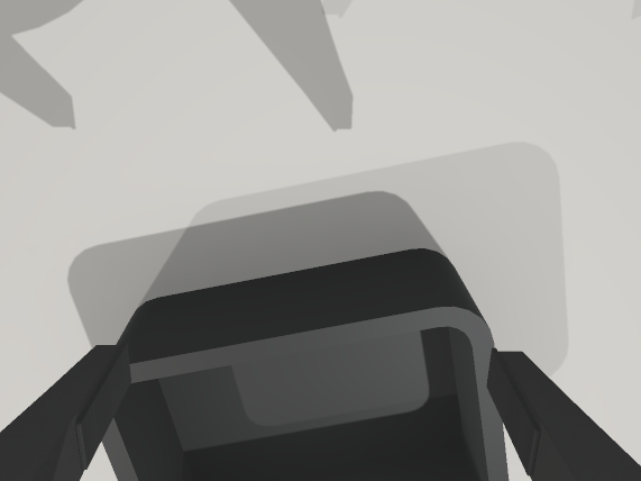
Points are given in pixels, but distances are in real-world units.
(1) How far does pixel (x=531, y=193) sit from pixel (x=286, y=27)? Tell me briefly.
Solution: 8 cm
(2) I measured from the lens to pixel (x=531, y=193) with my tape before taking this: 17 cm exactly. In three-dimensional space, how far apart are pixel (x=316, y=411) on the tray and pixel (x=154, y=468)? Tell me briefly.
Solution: 5 cm
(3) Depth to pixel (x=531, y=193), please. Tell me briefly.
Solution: You said it's 17 cm.
